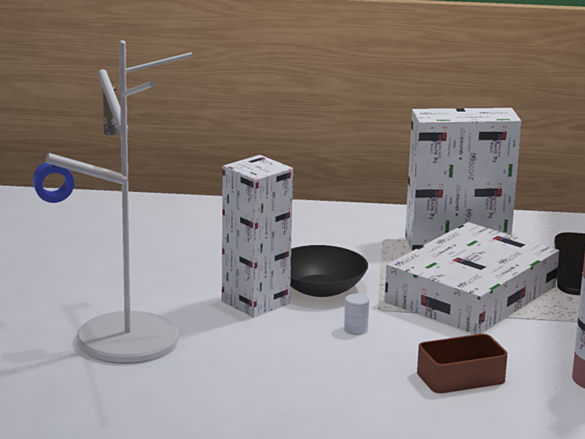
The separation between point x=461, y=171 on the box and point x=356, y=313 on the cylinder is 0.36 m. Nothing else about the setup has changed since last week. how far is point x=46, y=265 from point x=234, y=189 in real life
0.37 m
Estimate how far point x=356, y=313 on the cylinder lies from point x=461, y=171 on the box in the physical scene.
0.36 m
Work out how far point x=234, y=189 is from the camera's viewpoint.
2.18 m
